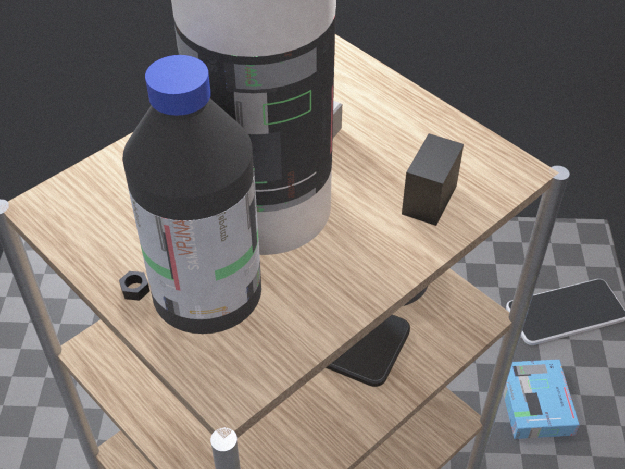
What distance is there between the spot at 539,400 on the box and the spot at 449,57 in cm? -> Roughly 194.9 cm
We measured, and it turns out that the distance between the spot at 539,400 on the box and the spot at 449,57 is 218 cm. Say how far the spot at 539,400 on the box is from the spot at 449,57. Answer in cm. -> 218 cm
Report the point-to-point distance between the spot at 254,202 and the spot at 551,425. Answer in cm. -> Roughly 76.1 cm
